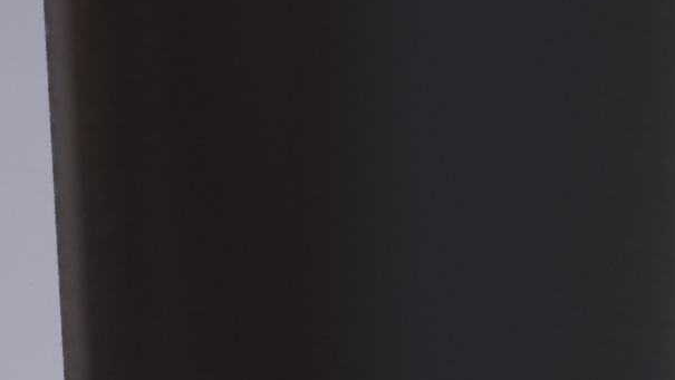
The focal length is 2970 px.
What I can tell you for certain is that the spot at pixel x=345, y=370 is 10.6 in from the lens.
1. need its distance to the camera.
10.6 in.
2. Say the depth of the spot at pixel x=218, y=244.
10.6 in from the camera.
